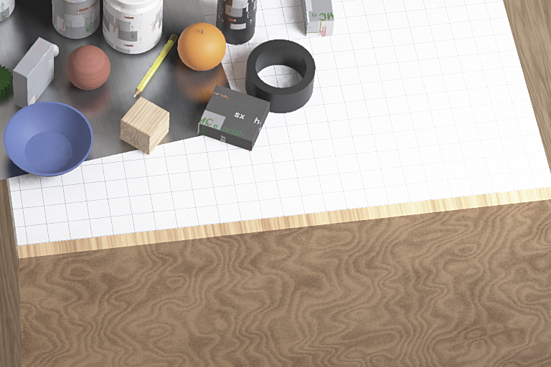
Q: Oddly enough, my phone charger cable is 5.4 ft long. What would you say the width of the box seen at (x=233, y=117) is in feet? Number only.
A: 0.3
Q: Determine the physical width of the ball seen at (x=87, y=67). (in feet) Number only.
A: 0.2
